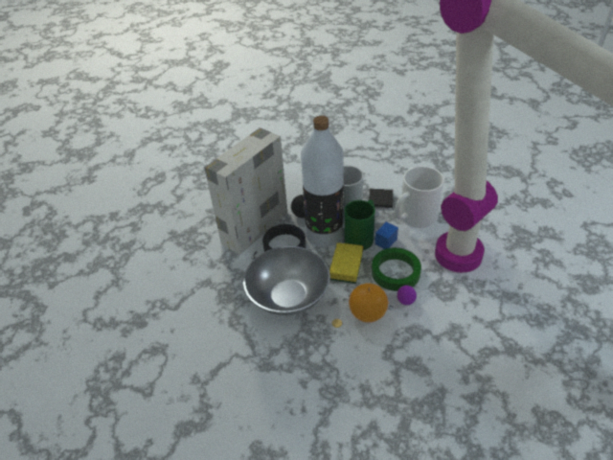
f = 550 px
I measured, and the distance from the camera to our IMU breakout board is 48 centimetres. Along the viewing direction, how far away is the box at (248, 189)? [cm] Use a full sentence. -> Along the camera's viewing axis, the box at (248, 189) is 117.6 centimetres out.
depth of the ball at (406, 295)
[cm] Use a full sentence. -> The range from the camera to the ball at (406, 295) is 110.5 centimetres.
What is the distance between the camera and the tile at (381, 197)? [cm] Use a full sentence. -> The tile at (381, 197) is at a depth of 135.7 centimetres.
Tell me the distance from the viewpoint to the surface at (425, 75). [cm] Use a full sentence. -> The z-distance from the camera to the surface at (425, 75) is 179.2 centimetres.
